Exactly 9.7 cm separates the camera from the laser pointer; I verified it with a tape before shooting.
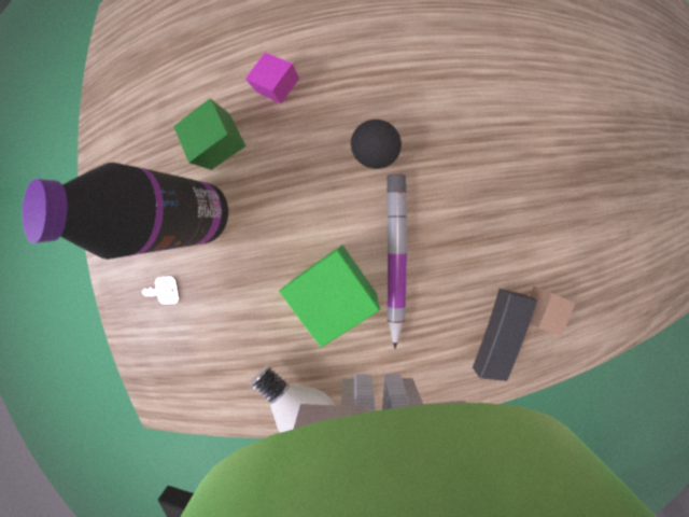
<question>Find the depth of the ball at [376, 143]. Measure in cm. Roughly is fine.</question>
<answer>20 cm</answer>
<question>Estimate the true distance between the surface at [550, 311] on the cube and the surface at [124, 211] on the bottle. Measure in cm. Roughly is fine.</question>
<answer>32 cm</answer>
